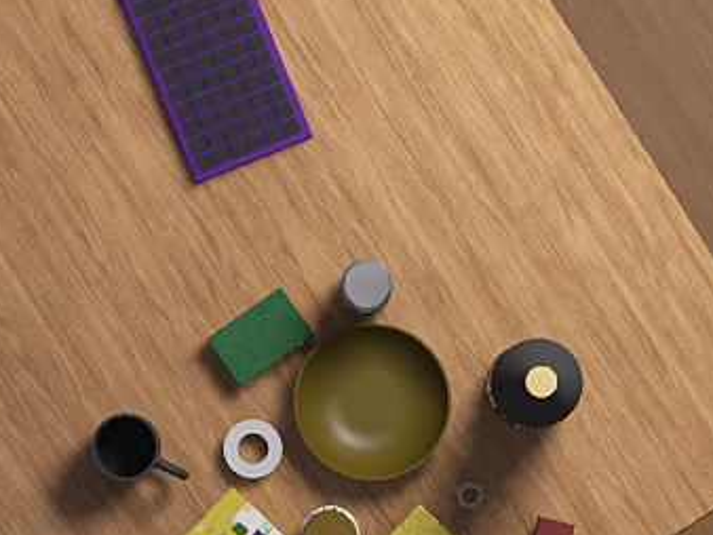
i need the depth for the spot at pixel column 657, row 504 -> 507 centimetres
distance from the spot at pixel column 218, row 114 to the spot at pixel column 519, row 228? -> 33 centimetres
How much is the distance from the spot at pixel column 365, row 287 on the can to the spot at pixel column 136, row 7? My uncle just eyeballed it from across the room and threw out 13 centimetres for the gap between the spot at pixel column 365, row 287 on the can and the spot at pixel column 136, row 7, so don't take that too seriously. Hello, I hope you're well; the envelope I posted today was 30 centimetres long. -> 39 centimetres
